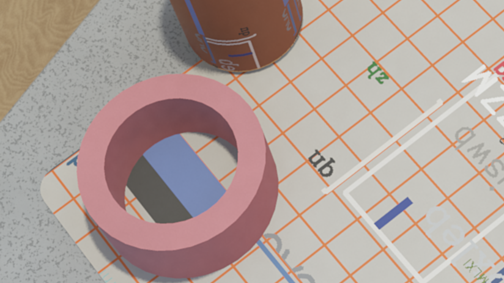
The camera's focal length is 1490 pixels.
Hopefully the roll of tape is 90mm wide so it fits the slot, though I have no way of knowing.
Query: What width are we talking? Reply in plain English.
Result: About 105mm.
